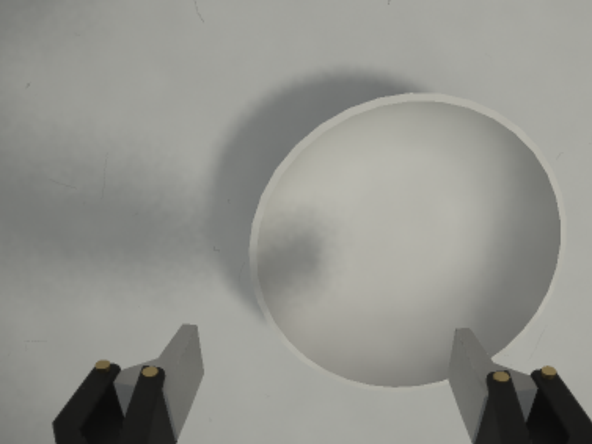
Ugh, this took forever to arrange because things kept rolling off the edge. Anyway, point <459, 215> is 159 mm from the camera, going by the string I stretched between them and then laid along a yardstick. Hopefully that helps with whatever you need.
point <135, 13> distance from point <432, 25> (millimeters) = 109
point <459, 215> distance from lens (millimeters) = 159
